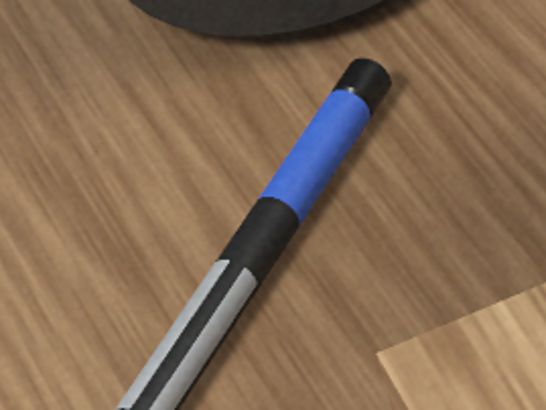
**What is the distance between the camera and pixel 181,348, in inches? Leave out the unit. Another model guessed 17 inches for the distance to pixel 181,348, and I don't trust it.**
14.3

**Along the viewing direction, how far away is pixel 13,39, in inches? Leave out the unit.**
17.3

